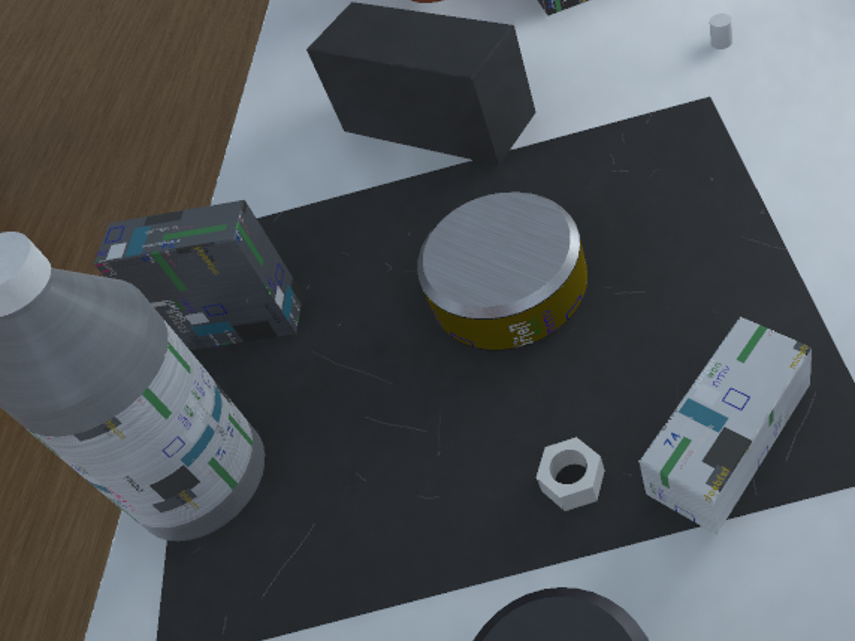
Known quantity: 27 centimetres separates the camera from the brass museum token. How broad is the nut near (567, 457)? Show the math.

Depth ≈ 39.8 cm
Edge pixels: (540, 483), (601, 464)
Size in the image = sqrt((601 - 540)^2 + (483 - 464)^2) = 64 px
Focal length ≈ 920 px
Actual size = depth * size in the image / focal length = 39.8 * 64 / 920 = 2.8 cm
